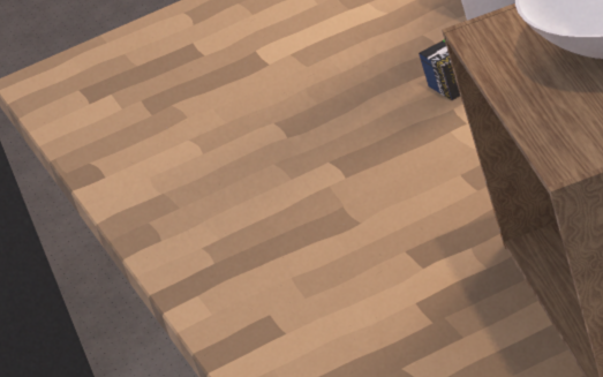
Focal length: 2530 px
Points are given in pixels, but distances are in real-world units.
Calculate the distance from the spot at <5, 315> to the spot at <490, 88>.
1.7 m.
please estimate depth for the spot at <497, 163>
2.2 m.
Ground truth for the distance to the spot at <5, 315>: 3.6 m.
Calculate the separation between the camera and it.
3.6 m.
